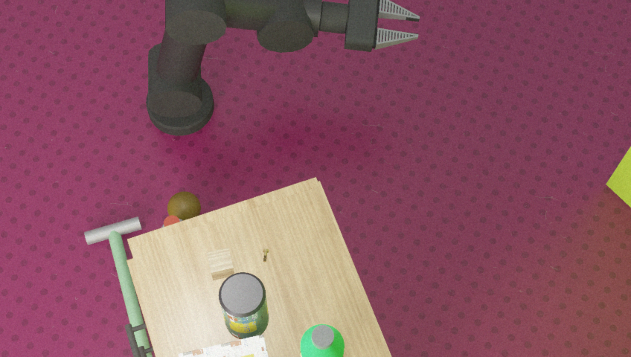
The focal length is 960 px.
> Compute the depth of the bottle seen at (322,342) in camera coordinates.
4.2 ft
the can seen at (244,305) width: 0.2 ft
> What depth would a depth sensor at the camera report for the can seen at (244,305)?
4.3 ft
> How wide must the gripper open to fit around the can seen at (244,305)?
0.2 ft
